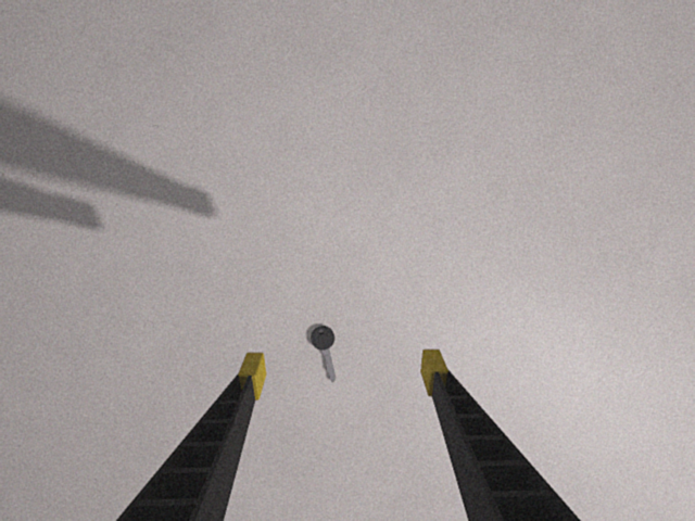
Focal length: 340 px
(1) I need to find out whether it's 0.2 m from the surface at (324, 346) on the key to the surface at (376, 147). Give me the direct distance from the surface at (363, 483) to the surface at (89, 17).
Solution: Roughly 0.4 m.
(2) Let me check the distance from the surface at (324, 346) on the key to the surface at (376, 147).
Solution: Roughly 0.16 m.
